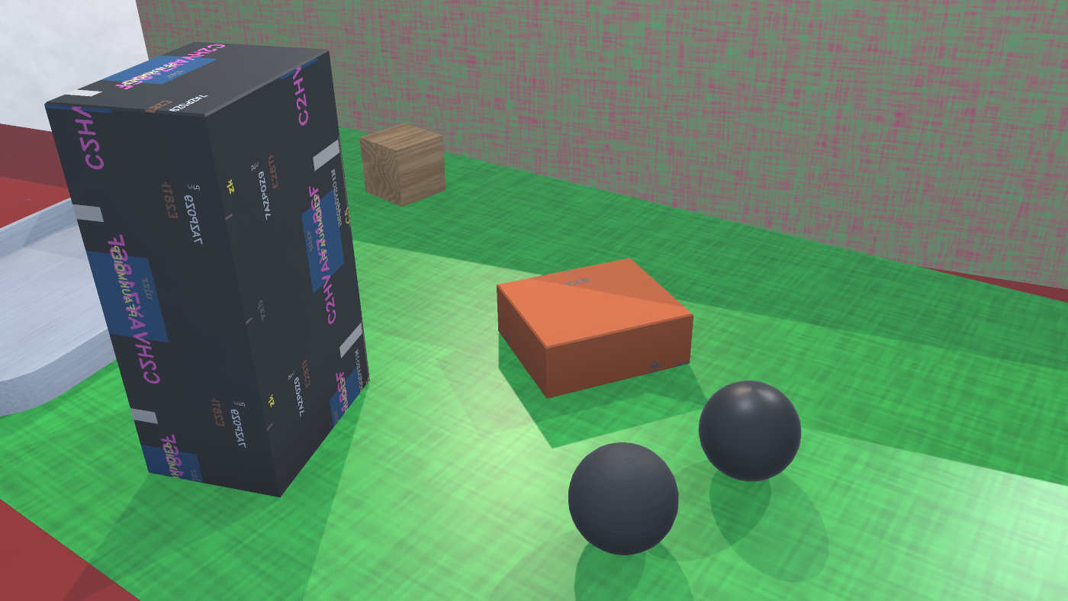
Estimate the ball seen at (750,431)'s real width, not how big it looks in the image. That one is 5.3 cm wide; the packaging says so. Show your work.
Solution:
True size = 5.3 cm, as given
Answer: 5.3 cm
